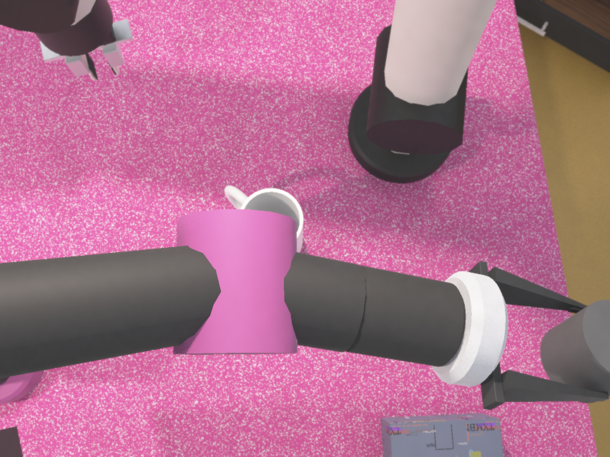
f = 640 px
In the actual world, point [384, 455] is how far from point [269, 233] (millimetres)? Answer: 437 mm.
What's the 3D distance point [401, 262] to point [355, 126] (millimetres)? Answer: 169 mm.
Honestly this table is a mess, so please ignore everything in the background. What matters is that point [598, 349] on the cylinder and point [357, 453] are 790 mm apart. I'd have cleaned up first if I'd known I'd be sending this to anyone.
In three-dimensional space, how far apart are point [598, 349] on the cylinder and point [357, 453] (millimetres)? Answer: 790 mm.
